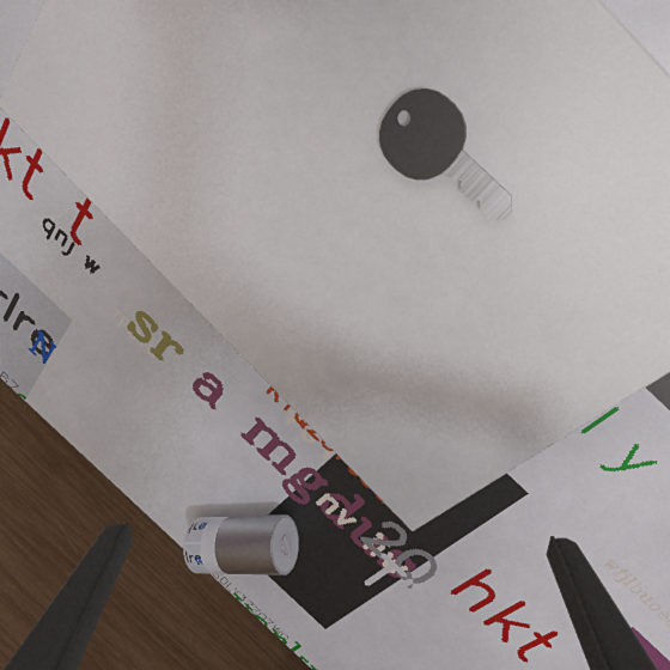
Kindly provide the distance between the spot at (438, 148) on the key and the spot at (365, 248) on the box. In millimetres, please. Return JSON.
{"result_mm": 35}
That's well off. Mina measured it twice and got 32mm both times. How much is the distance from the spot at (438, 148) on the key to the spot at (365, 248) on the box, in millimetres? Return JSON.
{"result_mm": 32}
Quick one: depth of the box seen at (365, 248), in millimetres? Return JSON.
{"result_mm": 157}
